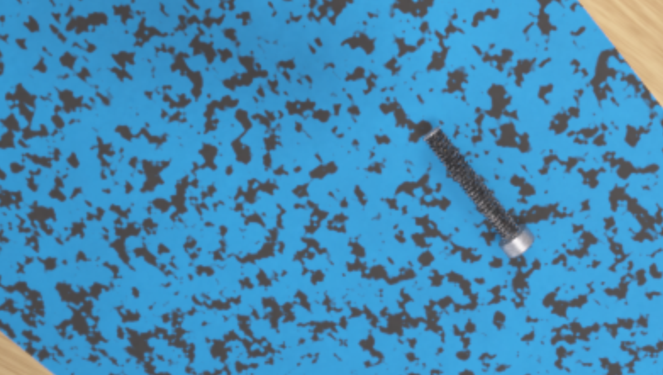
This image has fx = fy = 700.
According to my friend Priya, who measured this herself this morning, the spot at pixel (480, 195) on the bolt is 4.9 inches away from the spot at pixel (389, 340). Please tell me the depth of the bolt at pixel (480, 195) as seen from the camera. 15.9 inches
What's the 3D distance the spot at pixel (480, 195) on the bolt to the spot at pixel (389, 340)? 4.9 inches
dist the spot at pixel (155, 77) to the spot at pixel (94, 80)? 1.5 inches
